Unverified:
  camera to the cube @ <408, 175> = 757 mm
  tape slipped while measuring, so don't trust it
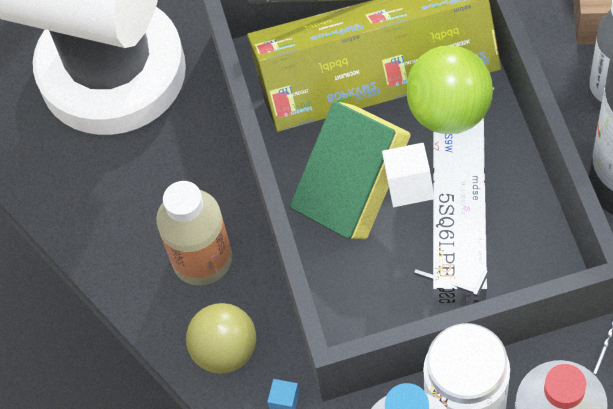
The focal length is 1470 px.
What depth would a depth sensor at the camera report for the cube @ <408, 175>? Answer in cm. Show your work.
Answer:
True size ≈ 3.4 cm
Edges: (388, 179), (429, 170)
Size in the image = sqrt((429 - 388)^2 + (179 - 170)^2) = 42 px
Distance = focal length * true size / size in the image = 1470 * 3.4 / 42 = 119.0 cm
